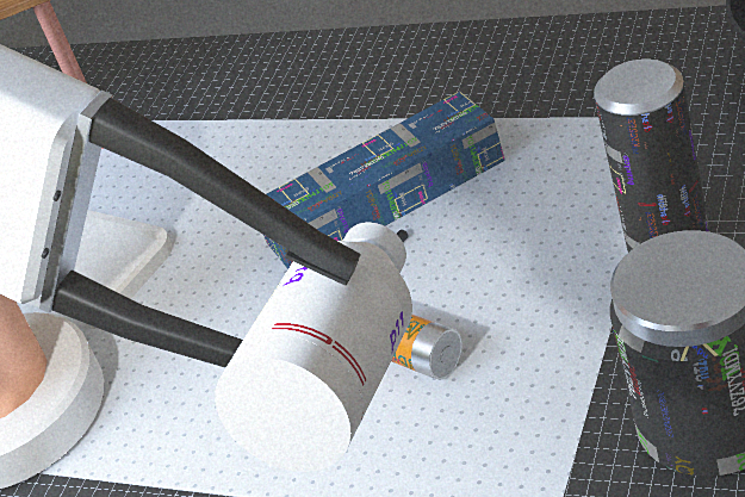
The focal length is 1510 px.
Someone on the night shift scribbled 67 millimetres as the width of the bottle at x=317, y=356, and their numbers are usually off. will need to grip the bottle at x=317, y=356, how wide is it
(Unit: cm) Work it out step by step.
Depth ≈ 61.6 cm
Edge pixels: (262, 312), (384, 374)
Apparent size = sqrt((384 - 262)^2 + (374 - 312)^2) = 137 px
True size = depth * apparent size / focal length = 61.6 * 137 / 1510 = 5.6 cm
